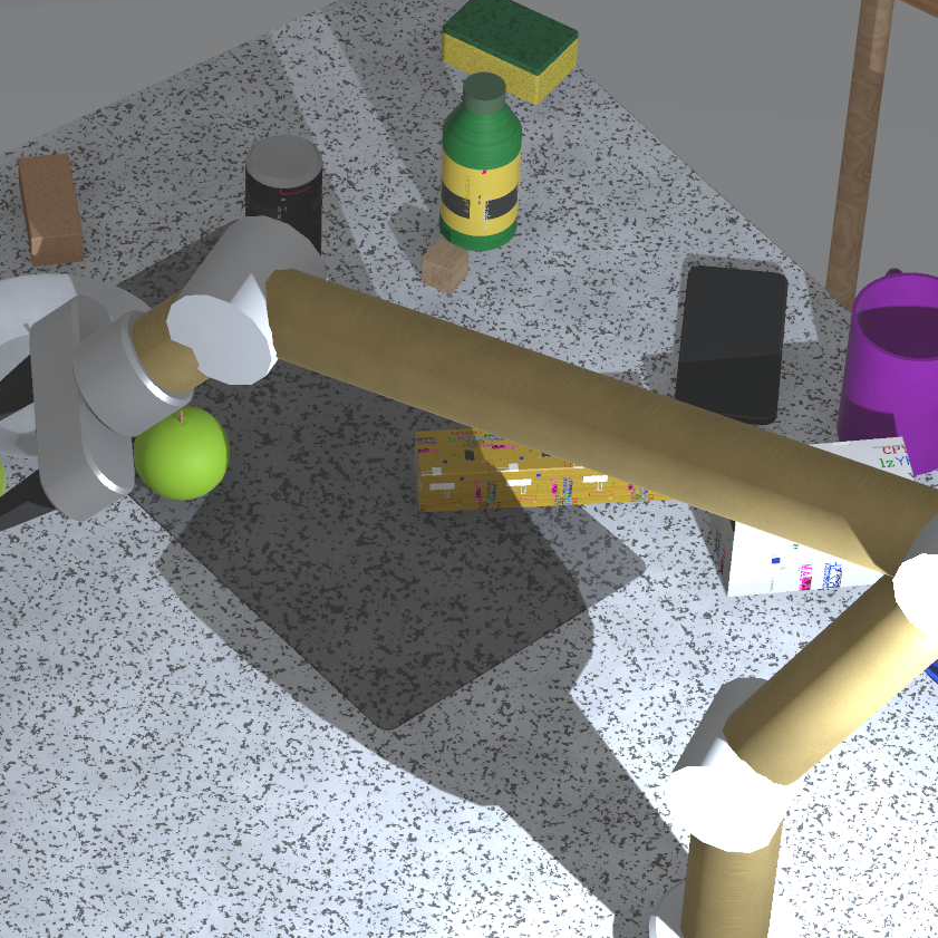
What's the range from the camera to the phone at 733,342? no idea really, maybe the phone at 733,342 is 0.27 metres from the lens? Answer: approximately 3.23 metres
